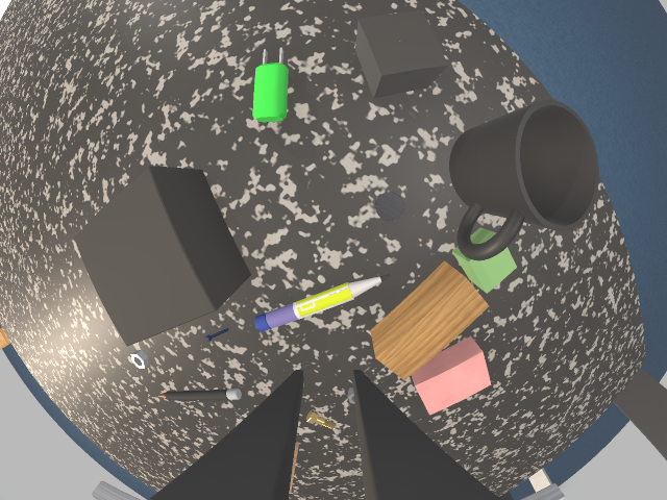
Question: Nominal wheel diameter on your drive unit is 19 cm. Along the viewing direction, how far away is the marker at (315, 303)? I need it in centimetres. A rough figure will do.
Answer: Roughly 20 cm from the viewpoint.

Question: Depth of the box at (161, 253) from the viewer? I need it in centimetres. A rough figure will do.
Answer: Maybe 14 cm.

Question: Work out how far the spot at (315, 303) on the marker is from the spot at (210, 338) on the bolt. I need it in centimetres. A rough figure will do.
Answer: I get 11 cm.

